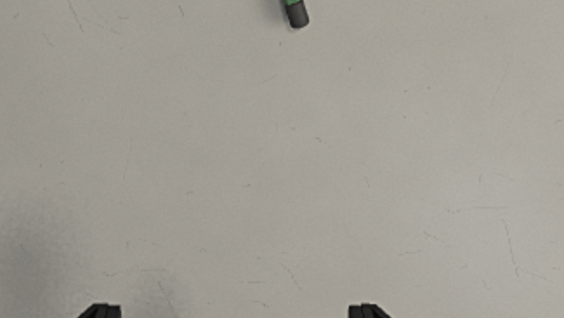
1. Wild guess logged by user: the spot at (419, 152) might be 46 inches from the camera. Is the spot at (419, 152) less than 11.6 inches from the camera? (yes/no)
No.
